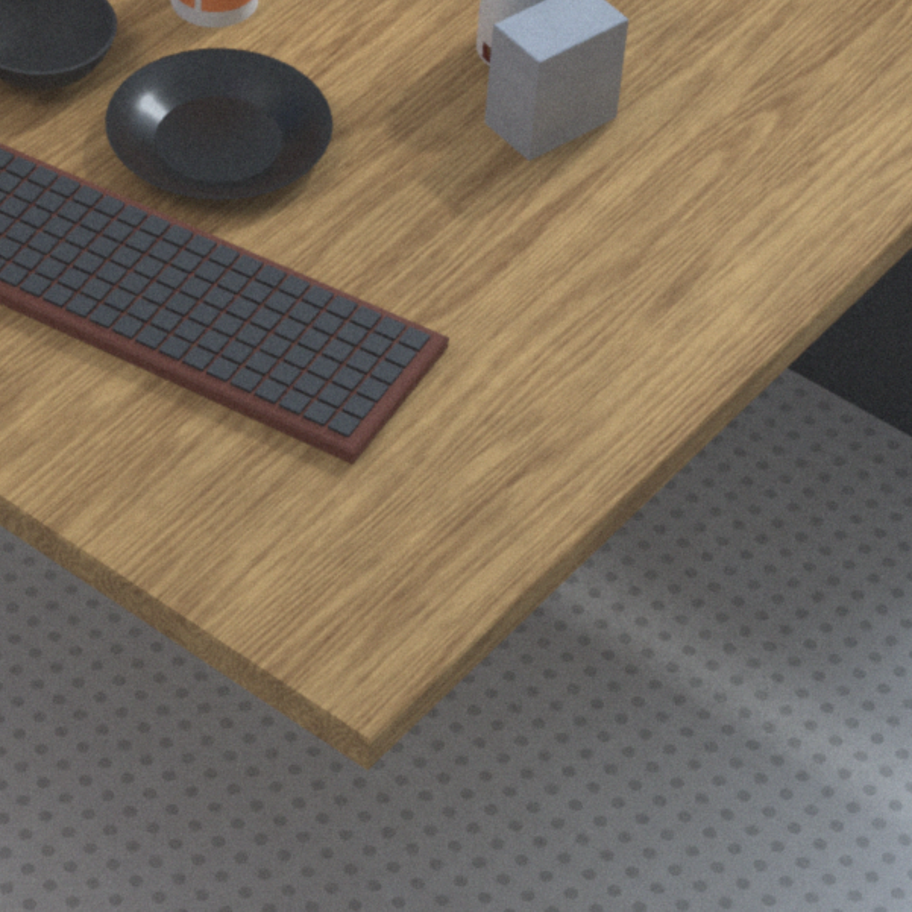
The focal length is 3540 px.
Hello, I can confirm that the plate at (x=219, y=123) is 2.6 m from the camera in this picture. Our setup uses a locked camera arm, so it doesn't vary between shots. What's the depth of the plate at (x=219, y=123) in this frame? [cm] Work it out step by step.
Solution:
Distance ≈ 260.0 cm (from the question)
Answer: 260.0 cm
